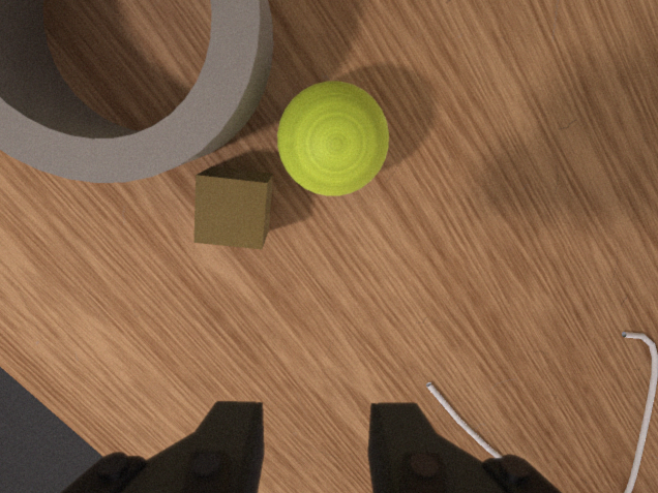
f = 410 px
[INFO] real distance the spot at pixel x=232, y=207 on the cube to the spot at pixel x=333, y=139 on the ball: 4.9 centimeters
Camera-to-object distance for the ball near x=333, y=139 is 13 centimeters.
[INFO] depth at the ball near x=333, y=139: 13 centimeters
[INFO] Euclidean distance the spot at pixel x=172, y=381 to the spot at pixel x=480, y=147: 17.9 centimeters
